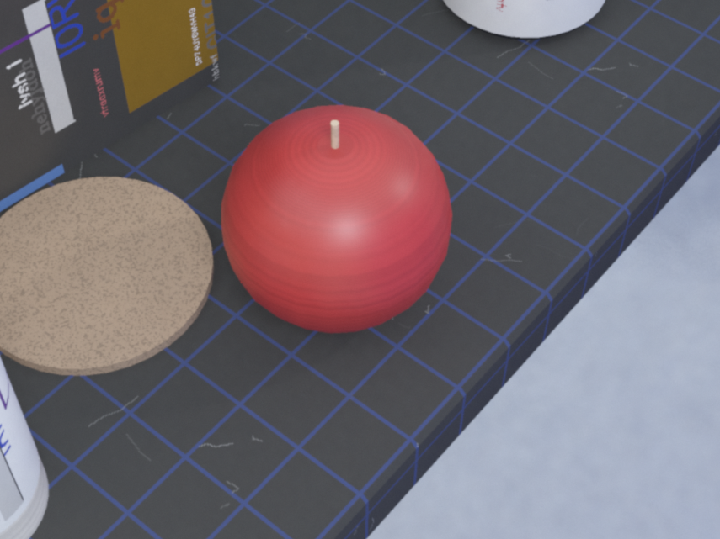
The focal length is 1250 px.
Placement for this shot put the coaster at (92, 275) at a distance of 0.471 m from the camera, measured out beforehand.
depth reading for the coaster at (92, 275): 0.471 m.
